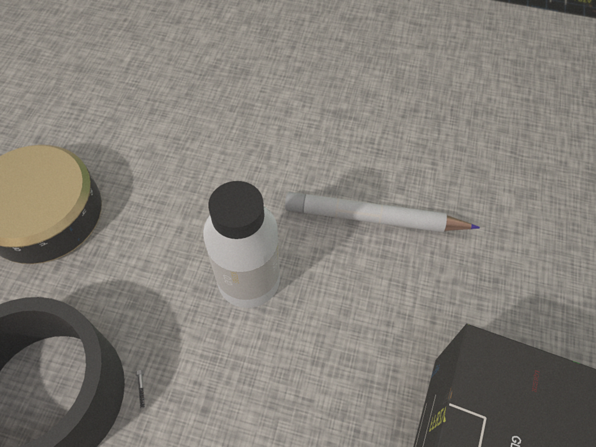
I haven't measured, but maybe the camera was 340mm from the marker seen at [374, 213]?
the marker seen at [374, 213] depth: 389mm
